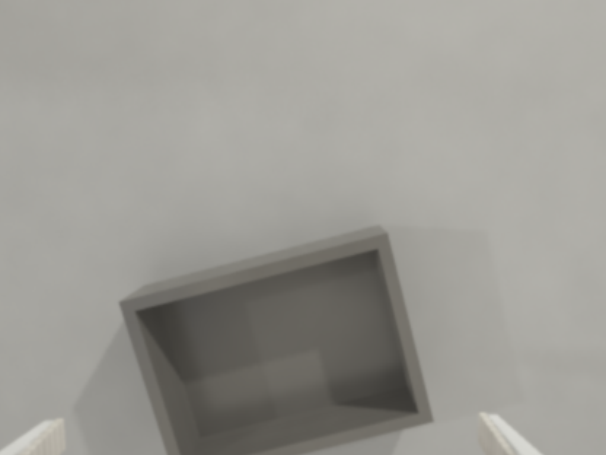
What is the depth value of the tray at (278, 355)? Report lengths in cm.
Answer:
22 centimeters.
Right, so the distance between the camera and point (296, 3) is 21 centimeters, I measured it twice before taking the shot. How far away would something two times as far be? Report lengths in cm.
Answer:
42 centimeters.
